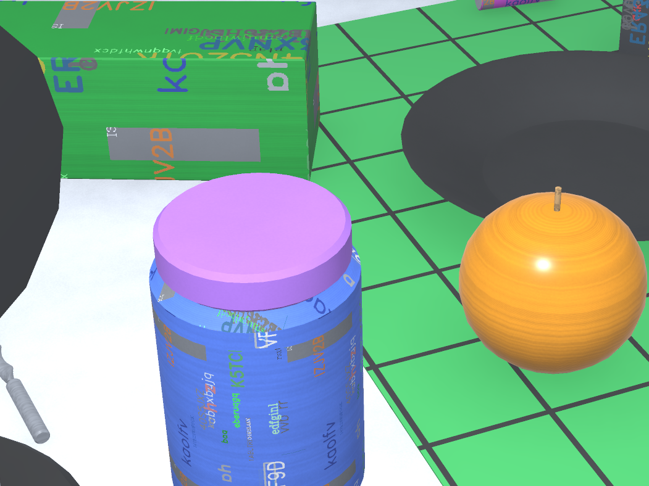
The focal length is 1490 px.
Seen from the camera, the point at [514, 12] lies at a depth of 91.1 cm.
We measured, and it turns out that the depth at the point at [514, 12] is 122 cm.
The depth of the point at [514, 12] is 122 cm.
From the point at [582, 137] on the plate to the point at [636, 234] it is 13.7 cm.
